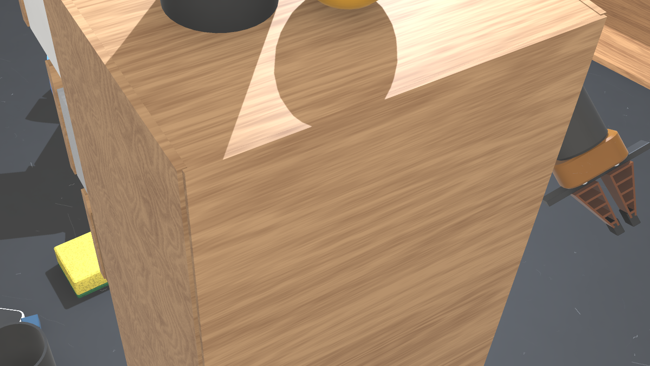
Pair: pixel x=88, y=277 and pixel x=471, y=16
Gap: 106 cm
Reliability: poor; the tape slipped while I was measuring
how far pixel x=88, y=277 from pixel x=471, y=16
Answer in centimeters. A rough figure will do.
68 cm.

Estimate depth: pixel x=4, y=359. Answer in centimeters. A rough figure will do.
94 cm.

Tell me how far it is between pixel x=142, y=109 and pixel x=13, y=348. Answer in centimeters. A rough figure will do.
60 cm.

